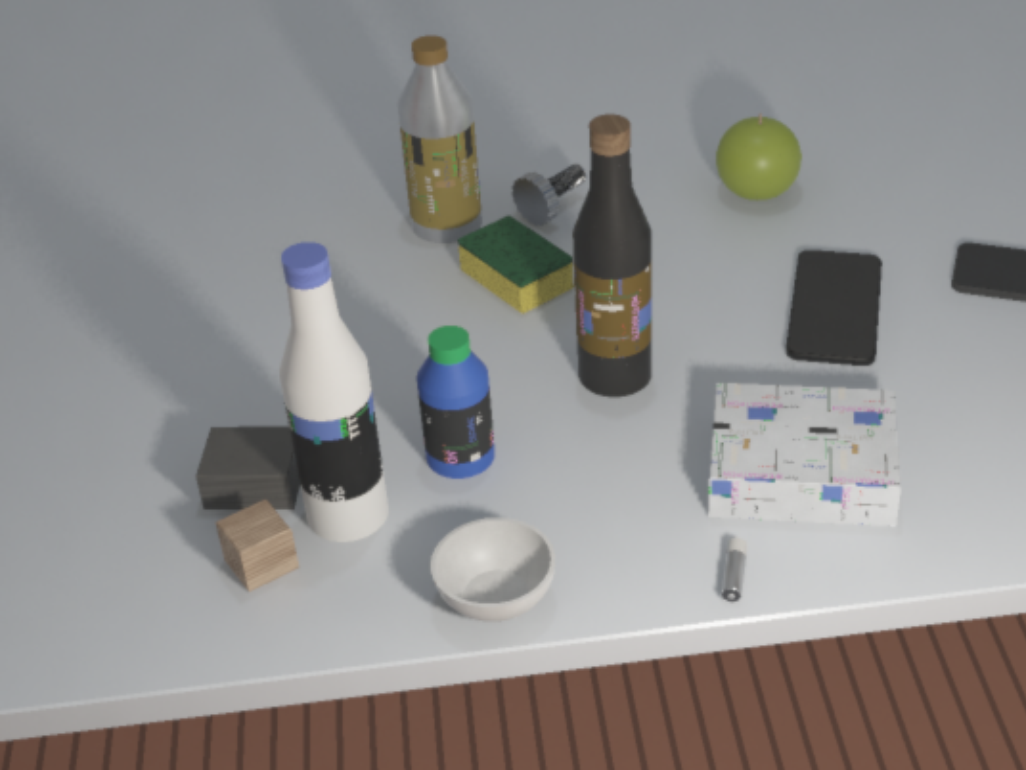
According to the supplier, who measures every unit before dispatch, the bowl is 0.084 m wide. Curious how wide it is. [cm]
8.4
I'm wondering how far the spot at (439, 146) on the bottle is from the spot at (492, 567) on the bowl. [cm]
42.8
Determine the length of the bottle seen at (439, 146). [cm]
18.6
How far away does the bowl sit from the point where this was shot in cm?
114.3
